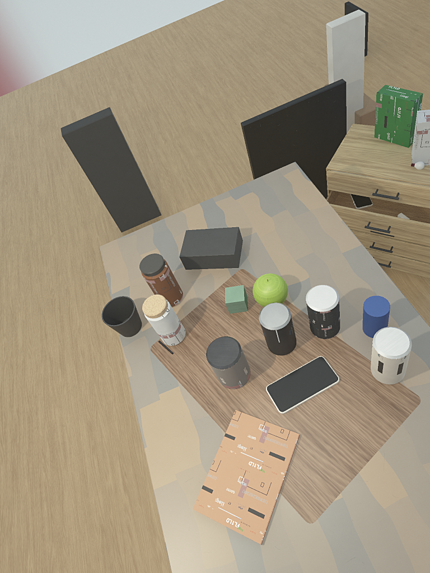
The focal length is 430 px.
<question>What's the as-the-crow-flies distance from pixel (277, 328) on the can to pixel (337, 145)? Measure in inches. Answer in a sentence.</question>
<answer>The direct distance between pixel (277, 328) on the can and pixel (337, 145) works out to 65.3 in.</answer>
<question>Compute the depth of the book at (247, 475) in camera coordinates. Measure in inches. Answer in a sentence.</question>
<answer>The depth of the book at (247, 475) is 32.1 in.</answer>
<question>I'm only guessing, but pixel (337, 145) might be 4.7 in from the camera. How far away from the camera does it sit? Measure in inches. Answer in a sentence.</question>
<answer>The range from the camera to pixel (337, 145) is 87.1 in.</answer>
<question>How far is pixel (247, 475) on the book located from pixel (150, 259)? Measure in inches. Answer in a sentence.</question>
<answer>The vector from pixel (247, 475) on the book to pixel (150, 259) has a length of 20.3 in.</answer>
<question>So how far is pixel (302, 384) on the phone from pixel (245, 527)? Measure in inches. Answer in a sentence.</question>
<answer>As the crow flies, pixel (302, 384) on the phone to pixel (245, 527) is 11.4 in.</answer>
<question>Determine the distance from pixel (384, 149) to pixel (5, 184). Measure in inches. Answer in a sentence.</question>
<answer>Taking depth into account, pixel (384, 149) and pixel (5, 184) are 115.1 in apart.</answer>
